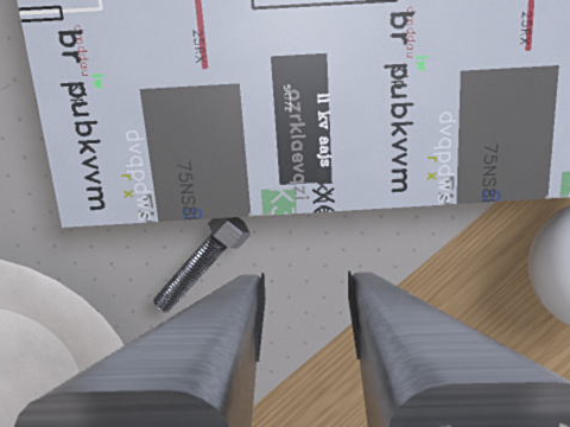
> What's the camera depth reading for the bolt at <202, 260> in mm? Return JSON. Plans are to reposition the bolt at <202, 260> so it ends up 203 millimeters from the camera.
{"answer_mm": 266}
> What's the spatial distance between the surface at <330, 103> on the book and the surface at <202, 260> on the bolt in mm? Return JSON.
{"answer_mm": 91}
